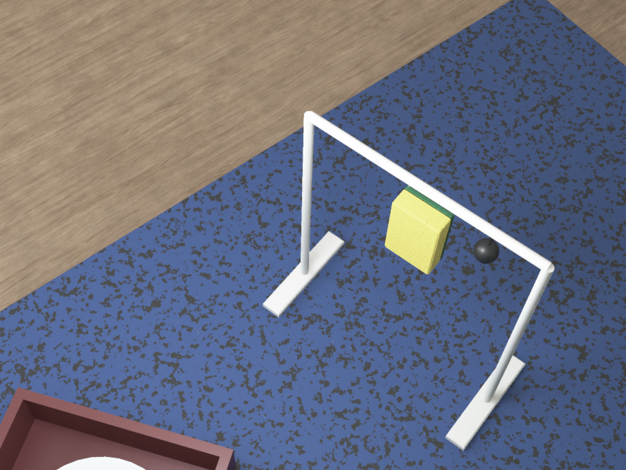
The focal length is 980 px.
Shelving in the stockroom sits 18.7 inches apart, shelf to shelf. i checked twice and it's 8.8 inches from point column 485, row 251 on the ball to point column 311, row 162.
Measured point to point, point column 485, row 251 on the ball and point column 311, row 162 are 8.8 inches apart.
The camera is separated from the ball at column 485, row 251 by 37.3 inches.
